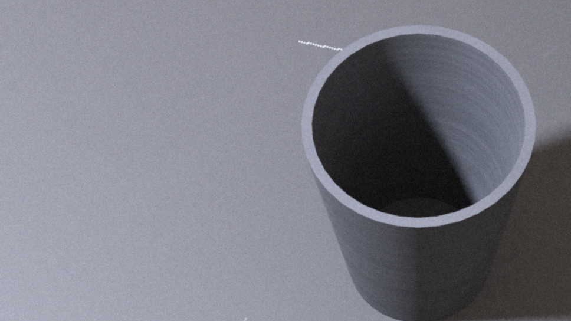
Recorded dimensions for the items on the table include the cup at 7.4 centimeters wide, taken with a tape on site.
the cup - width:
7.4 centimeters
